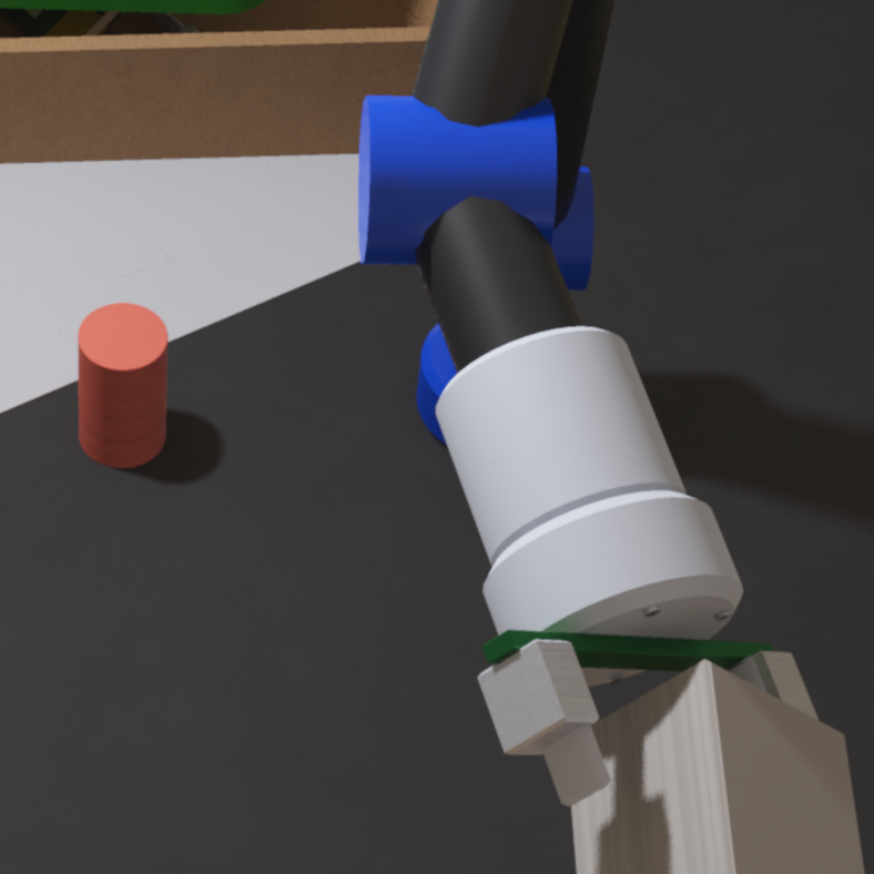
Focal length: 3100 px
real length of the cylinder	0.08 m
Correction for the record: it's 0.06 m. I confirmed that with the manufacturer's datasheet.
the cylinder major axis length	0.06 m
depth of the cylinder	1.05 m
